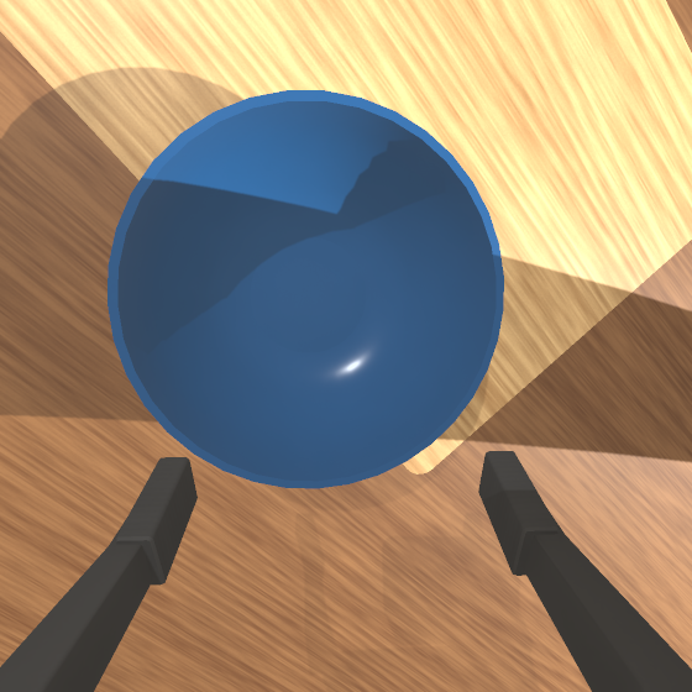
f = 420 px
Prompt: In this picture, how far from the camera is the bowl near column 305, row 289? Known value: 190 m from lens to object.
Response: That 190 m doesn't fit this picture. I'd estimate 188 mm.

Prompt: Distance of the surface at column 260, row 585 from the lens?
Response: Approx. 216 mm.

